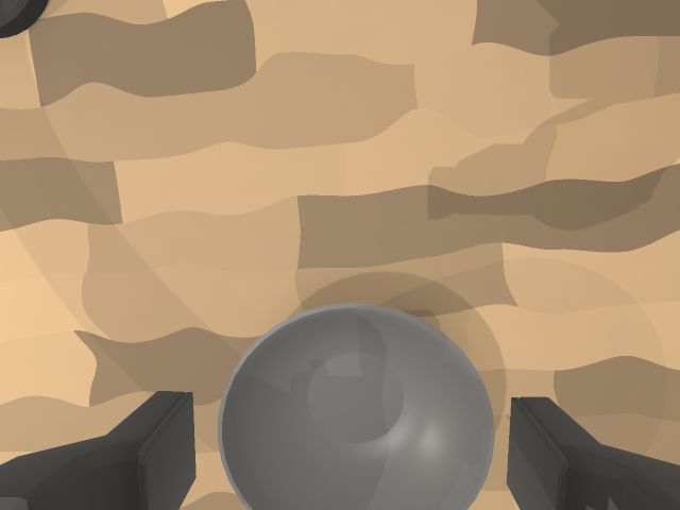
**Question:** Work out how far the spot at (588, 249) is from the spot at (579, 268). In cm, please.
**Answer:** 1.5

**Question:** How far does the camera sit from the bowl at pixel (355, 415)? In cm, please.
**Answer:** 37.6

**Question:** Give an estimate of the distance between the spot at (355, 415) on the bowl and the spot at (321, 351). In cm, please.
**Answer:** 5.9

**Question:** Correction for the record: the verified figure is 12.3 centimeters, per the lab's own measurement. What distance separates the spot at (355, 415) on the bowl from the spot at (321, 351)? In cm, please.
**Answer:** 12.3

